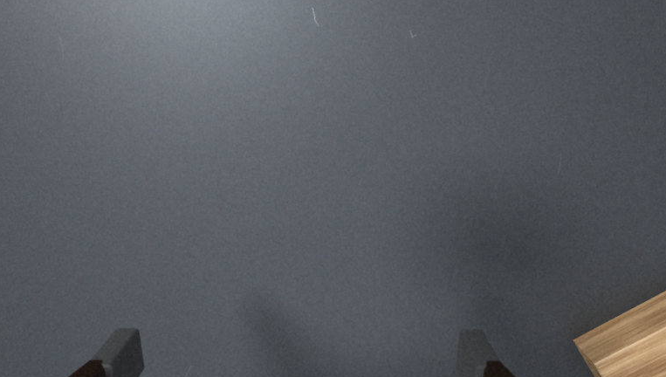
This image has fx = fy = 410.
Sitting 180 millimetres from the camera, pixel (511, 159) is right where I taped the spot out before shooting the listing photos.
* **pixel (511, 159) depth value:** 180 millimetres.
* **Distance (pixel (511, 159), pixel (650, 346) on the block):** 107 millimetres.
